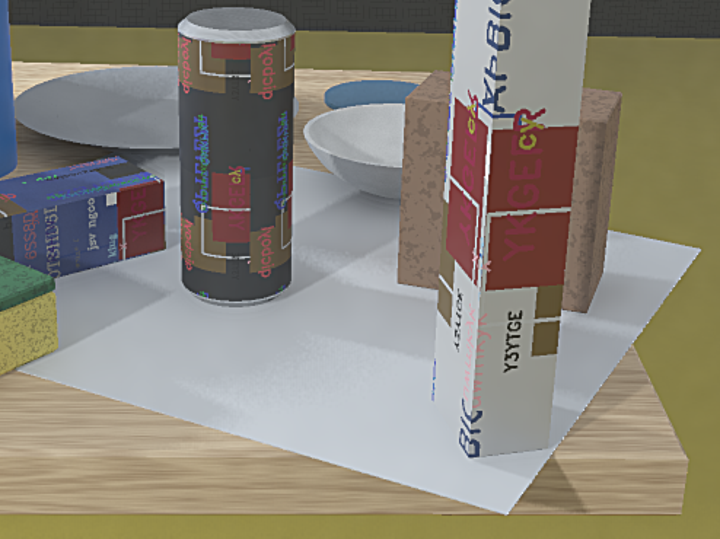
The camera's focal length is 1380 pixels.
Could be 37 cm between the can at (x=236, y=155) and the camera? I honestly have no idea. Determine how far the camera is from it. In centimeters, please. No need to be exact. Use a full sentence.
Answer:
The camera sees the can at (x=236, y=155) at a depth of 62 cm.
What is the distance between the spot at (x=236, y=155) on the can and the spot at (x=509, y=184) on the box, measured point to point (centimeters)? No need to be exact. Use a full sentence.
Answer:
The distance from the spot at (x=236, y=155) on the can to the spot at (x=509, y=184) on the box is 17 cm.
